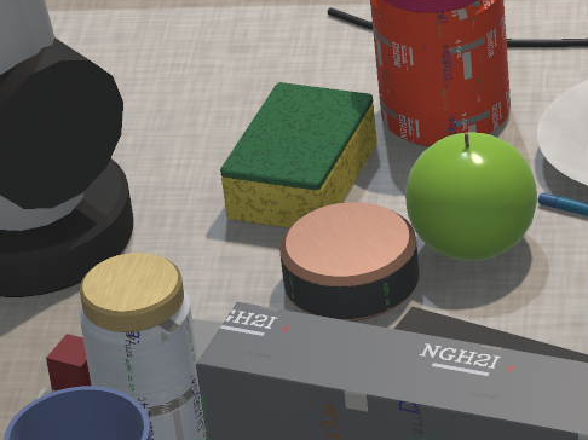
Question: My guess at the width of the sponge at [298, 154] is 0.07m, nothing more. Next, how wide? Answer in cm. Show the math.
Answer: Depth ≈ 190.5 cm
Edges: (249, 125), (349, 188)
Size in pixels = sqrt((349 - 249)^2 + (188 - 125)^2) = 118 px
Focal length ≈ 2920 px
Actual size = depth * size in pixels / focal length = 190.5 * 118 / 2920 = 7.7 cm
